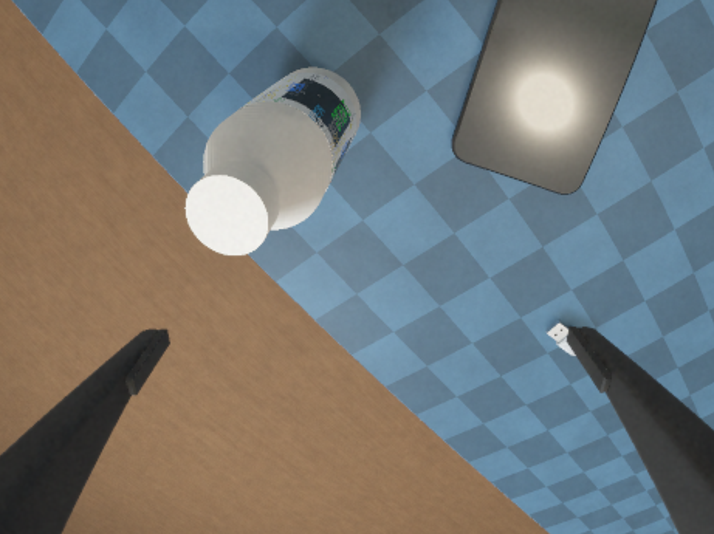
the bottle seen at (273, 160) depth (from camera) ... 17 cm
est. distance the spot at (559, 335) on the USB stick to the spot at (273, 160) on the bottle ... 23 cm
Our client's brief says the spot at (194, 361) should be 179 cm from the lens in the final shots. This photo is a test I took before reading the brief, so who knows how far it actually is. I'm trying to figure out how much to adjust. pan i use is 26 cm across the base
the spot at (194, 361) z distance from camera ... 164 cm
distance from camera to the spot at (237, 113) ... 18 cm
